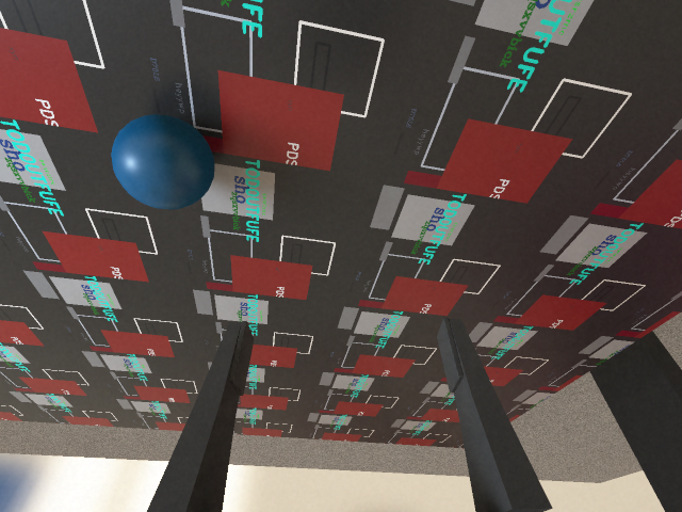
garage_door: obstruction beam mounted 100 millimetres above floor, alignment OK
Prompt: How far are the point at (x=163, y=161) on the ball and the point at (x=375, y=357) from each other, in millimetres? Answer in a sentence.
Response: The distance is about 412 millimetres.

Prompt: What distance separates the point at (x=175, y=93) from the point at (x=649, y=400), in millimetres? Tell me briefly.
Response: Straight line: 1425 millimetres.

